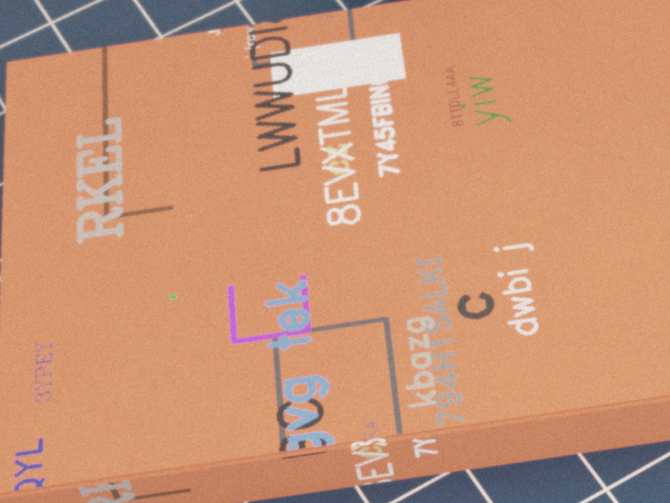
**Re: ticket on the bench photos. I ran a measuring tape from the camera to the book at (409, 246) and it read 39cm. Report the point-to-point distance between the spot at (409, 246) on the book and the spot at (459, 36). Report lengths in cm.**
6cm

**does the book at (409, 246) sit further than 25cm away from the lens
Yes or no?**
yes

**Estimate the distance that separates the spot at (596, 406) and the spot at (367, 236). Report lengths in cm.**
I get 6cm.

